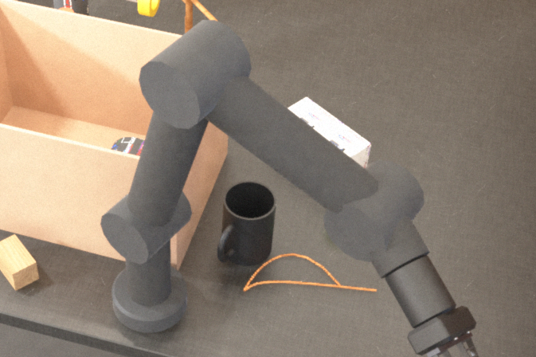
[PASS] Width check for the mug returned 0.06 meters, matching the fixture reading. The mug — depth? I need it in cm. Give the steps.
Actual size = 6.0 cm (your figure)
Edge pixels: (222, 220), (273, 226)
Apparent size = √((273 − 222)² + (226 − 220)²) = 51 px
Focal length ≈ 960 px
Distance = focal length × actual size ÷ apparent size = 960 × 6.0 ÷ 51 = 112.9 cm
